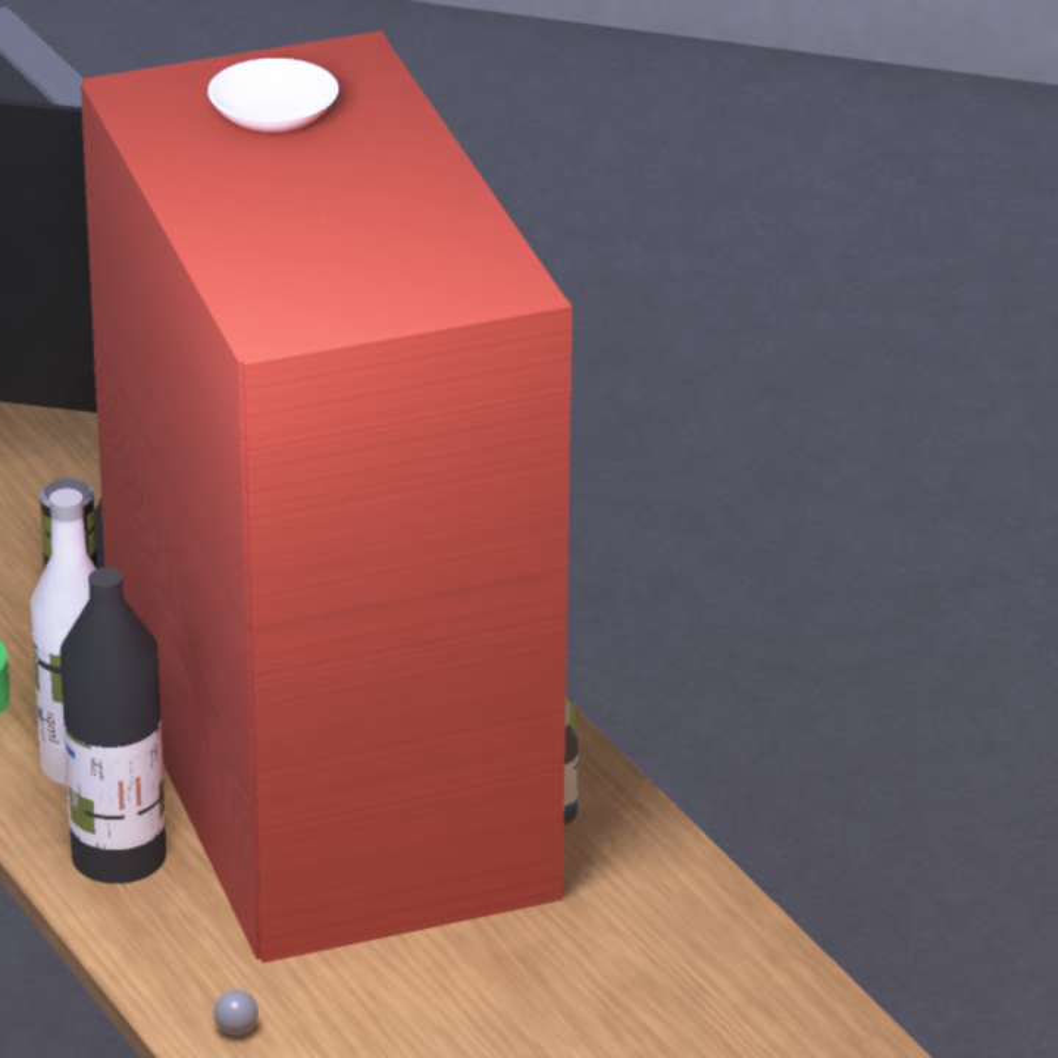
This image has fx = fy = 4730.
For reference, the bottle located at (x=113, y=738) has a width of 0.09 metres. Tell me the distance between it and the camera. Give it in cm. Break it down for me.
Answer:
Actual size = 9.0 cm (as stated)
Edge pixels: (63, 728), (160, 723)
Apparent size = √((160 − 63)² + (728 − 723)²) = 97 px
Distance from the camera = focal length × actual size ÷ apparent size = 4730 × 9.0 ÷ 97 = 438.9 cm
